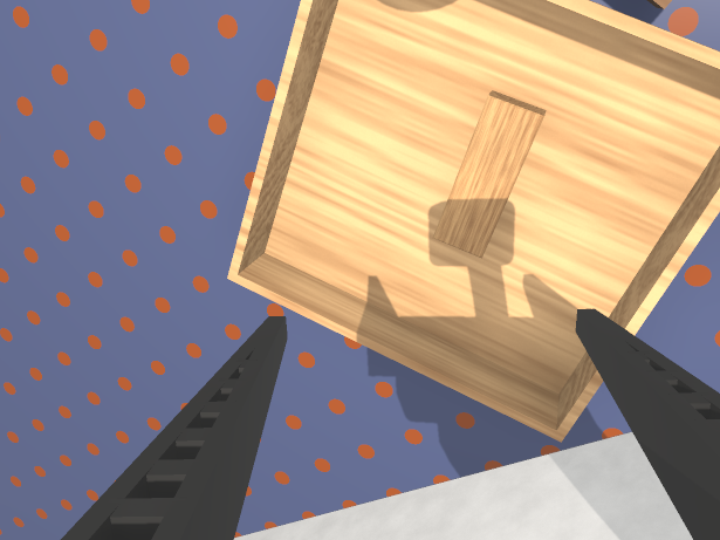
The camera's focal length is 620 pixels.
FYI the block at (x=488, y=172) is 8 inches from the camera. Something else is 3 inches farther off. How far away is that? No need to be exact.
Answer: 11 inches
